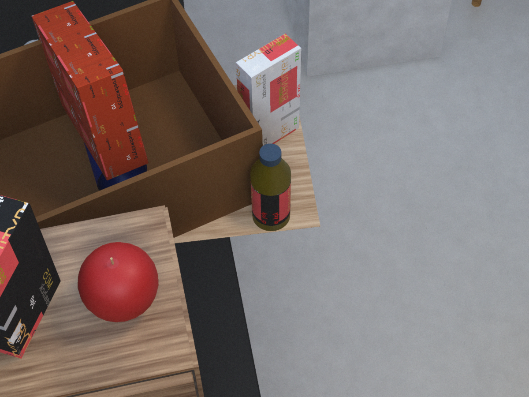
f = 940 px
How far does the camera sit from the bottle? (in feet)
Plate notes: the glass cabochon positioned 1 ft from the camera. 4.3 ft.
